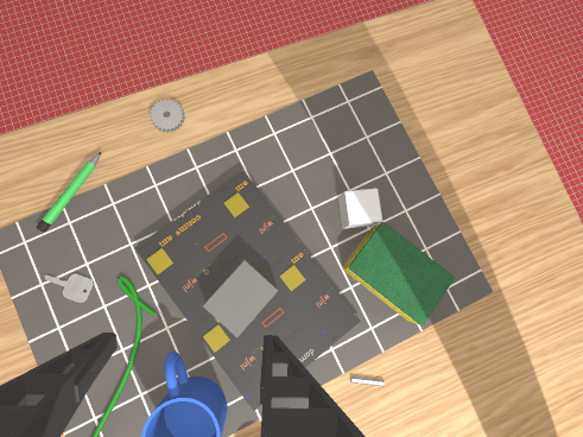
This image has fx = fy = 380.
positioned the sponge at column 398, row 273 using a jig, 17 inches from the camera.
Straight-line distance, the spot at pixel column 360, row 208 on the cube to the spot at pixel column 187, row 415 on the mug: 12 inches.
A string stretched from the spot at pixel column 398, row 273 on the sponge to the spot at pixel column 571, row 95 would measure 53 inches.
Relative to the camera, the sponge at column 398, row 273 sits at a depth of 17 inches.
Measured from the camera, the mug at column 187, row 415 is 17 inches away.
